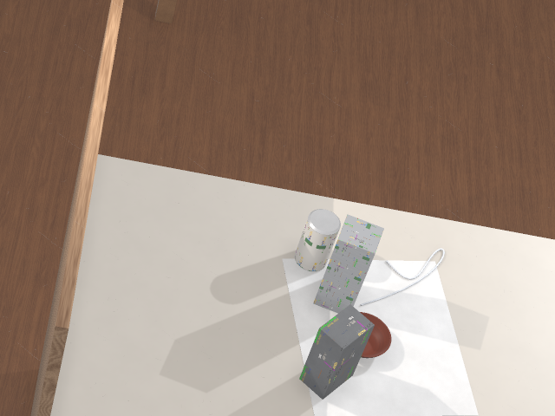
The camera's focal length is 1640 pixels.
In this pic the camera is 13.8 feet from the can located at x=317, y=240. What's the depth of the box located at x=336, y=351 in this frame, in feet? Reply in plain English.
The depth is 12.8 feet.

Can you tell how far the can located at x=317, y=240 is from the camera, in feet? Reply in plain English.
Based on your figure, 13.8 feet.

